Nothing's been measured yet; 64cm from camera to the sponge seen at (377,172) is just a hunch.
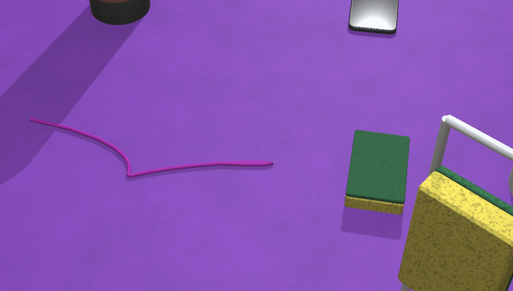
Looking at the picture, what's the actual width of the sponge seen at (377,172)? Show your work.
Distance from the camera: about 97.4 cm
Edges: (350, 167), (406, 176)
Size in pixels = sqrt((406 - 350)^2 + (176 - 167)^2) = 57 px
Focal length: about 830 px
Real size = distance from the camera * size in pixels / focal length = 97.4 * 57 / 830 = 6.7 cm
